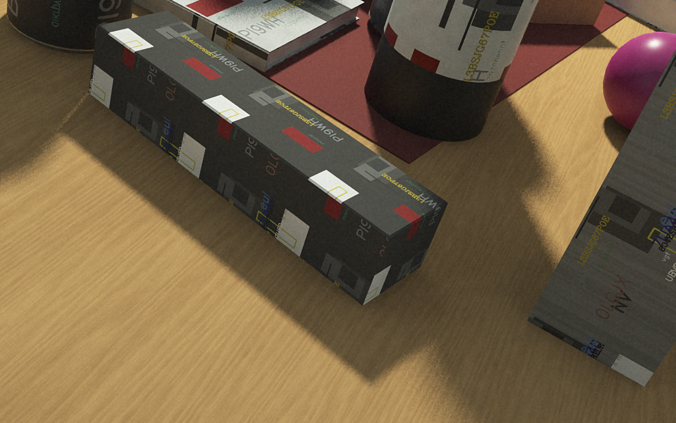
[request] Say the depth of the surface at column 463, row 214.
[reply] 0.47 meters
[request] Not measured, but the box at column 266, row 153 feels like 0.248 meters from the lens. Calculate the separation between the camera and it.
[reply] 0.396 meters
